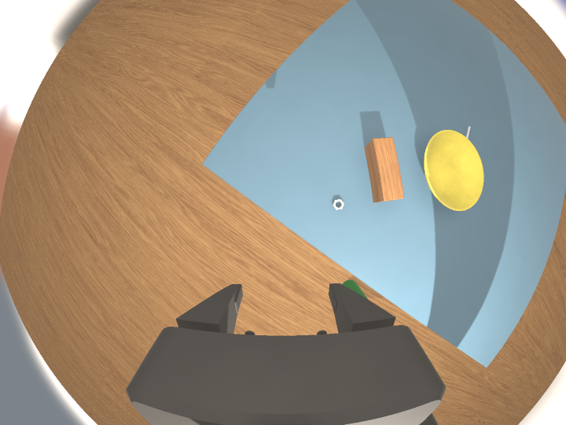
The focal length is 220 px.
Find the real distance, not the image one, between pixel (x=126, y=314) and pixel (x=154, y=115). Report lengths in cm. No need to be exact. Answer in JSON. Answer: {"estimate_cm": 140}
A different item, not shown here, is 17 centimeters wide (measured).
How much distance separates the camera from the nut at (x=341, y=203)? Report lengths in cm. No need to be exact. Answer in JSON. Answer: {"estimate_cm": 35}
